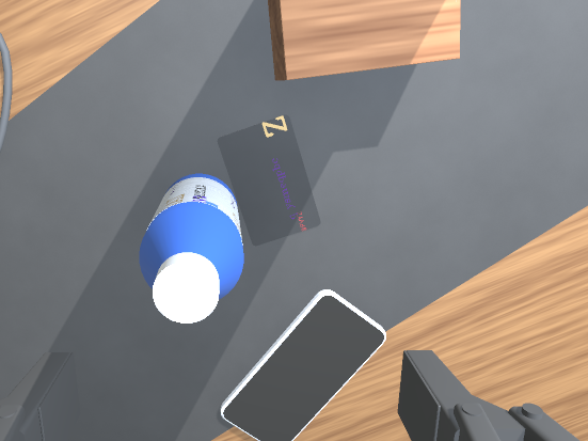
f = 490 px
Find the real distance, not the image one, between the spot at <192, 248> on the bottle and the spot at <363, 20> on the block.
158 mm or so.
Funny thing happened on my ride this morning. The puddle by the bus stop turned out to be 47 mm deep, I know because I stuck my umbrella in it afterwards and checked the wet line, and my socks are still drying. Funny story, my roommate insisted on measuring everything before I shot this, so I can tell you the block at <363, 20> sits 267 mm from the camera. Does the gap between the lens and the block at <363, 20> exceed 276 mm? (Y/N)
N.
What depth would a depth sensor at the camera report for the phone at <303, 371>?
That's 378 mm.
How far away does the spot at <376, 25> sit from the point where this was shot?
The depth is 269 mm.
